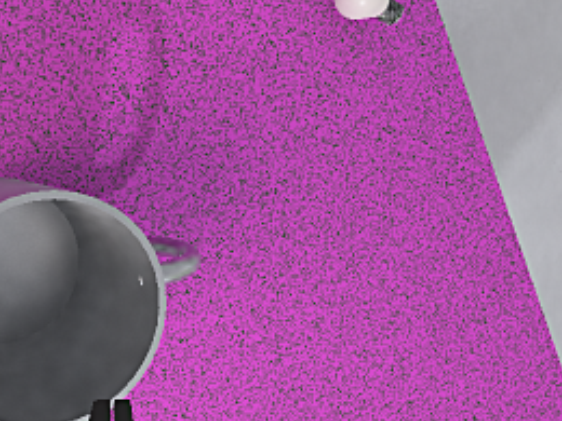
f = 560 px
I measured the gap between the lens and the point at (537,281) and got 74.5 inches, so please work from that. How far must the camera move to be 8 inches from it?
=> 66.5 inches
